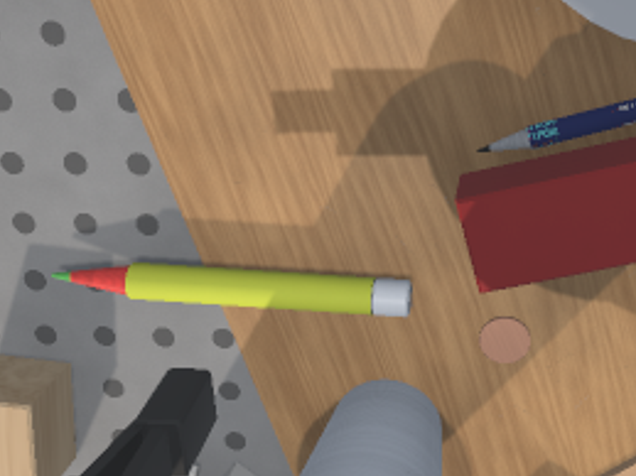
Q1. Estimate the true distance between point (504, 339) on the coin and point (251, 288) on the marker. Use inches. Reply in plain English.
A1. Around 4.2 inches, point to point.

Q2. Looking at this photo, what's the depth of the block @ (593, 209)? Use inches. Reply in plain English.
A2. Estimated at 11.8 inches.

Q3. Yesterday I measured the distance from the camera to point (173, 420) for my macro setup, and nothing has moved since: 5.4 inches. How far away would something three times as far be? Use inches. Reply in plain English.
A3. That comes to 16.2 inches.

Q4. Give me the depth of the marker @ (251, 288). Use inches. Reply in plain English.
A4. 14.4 inches from the camera.

